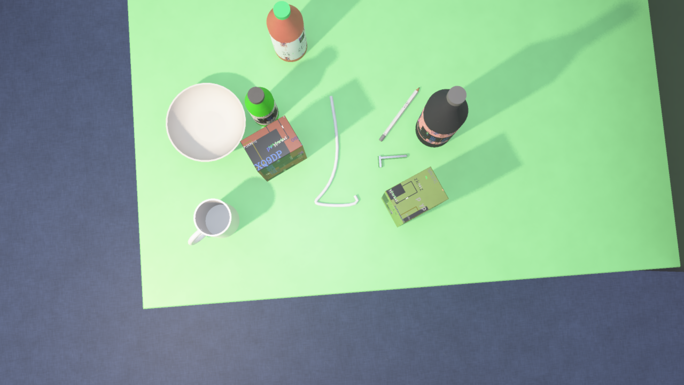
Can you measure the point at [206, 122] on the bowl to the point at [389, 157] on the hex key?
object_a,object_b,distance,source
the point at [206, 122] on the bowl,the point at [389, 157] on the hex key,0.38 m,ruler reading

0.38 m

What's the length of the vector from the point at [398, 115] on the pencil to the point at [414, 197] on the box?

0.23 m

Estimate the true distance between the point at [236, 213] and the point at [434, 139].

0.41 m

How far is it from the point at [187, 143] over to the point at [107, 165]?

1.02 m

